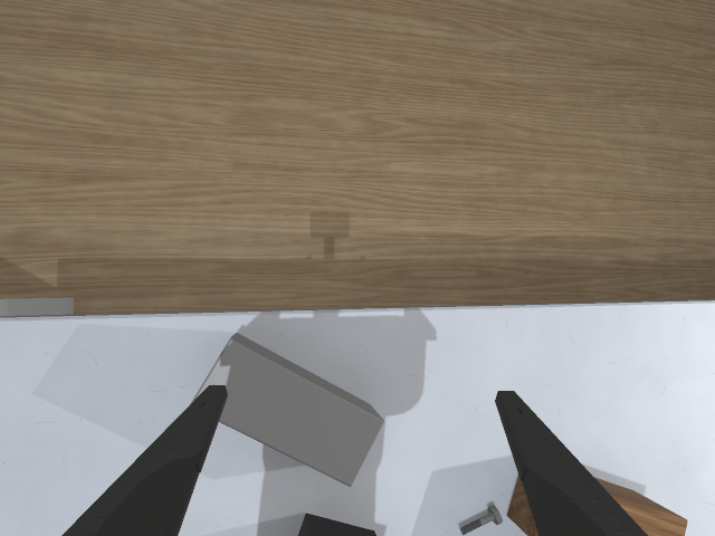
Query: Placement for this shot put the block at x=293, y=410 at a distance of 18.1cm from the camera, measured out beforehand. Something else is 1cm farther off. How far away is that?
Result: Going by the figure you gave, it's 19.1cm.
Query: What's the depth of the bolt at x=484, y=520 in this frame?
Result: The depth is 22.3cm.
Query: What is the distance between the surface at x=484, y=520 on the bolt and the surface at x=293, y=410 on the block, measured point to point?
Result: I get 13.8cm.
